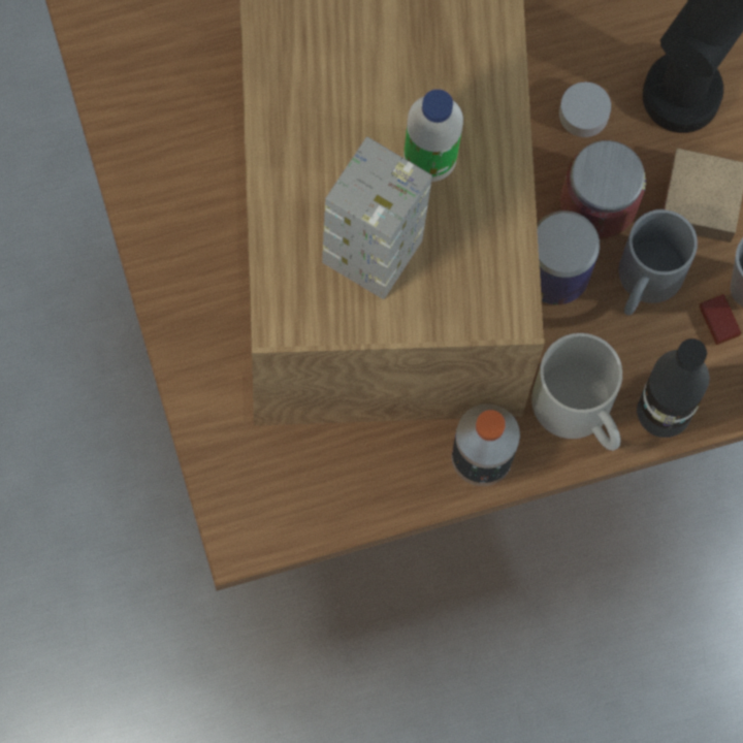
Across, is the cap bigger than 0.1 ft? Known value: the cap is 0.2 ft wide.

Yep.

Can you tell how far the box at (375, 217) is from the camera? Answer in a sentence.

Relative to the camera, the box at (375, 217) sits at a depth of 10.2 ft.

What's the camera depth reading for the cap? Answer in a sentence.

The cap has a depth from the camera of 12.1 ft.

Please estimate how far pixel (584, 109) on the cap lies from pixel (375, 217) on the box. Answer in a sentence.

Taking depth into account, pixel (584, 109) on the cap and pixel (375, 217) on the box are 2.1 ft apart.

